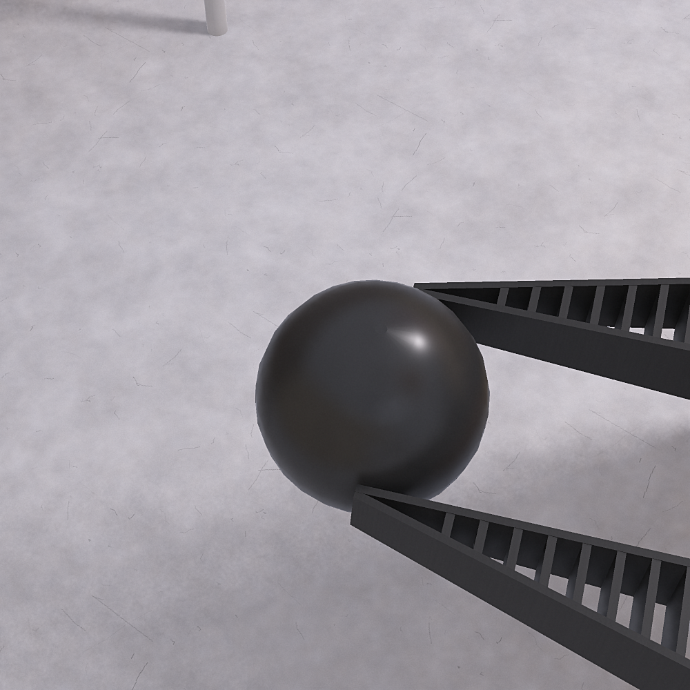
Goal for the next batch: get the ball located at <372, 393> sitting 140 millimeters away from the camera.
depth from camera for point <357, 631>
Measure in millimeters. 1459 millimeters
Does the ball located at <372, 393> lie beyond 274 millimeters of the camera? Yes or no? yes
